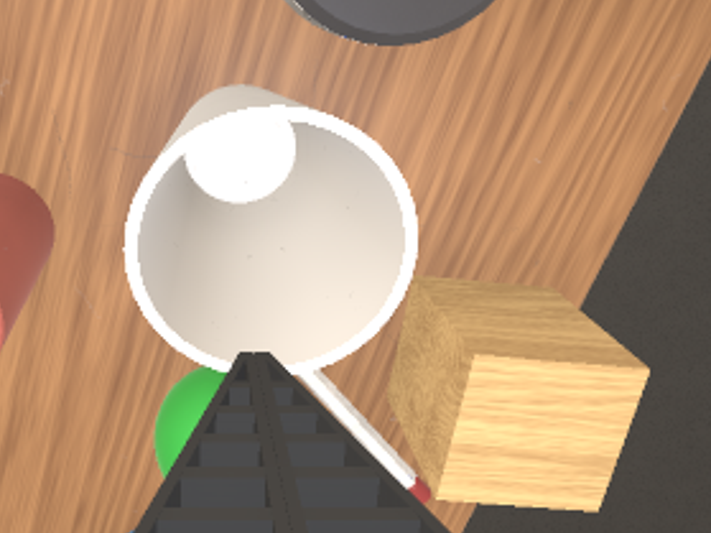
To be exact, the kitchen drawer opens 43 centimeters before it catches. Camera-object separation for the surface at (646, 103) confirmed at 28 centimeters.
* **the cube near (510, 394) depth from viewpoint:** 24.5 centimeters
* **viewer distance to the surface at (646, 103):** 28 centimeters
